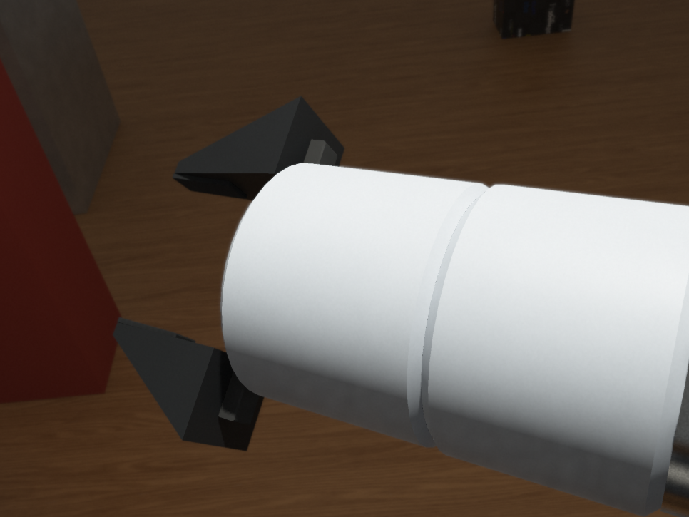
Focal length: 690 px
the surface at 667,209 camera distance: 15.8 cm.
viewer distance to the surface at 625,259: 14.5 cm.
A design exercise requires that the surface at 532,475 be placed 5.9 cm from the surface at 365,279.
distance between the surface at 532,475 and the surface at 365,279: 6.1 cm.
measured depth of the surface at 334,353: 17.1 cm.
